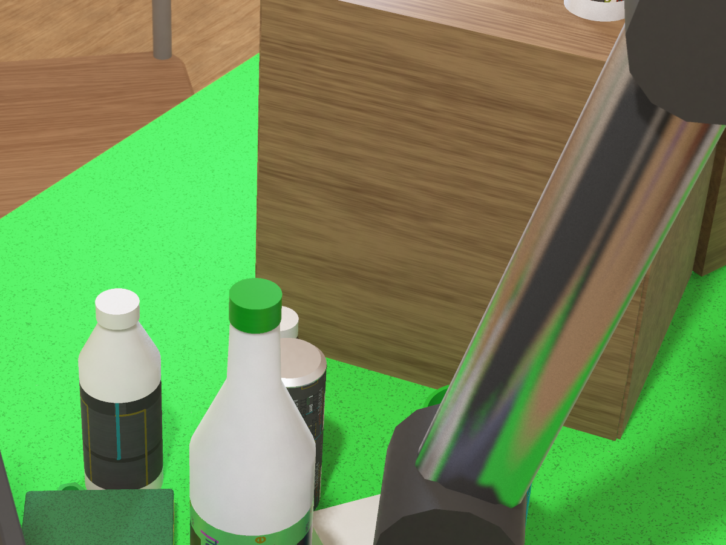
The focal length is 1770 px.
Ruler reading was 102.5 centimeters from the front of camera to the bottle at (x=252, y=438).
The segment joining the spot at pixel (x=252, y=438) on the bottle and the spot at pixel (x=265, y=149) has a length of 37.2 centimeters.
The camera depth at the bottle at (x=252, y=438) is 102.5 centimeters.
